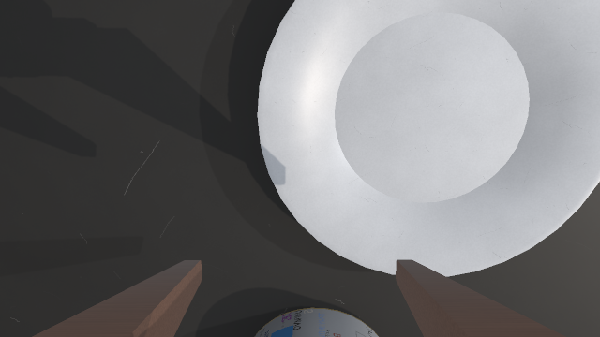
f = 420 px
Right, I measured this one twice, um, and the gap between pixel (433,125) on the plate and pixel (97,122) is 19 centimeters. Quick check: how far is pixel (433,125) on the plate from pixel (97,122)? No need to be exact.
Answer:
19 centimeters
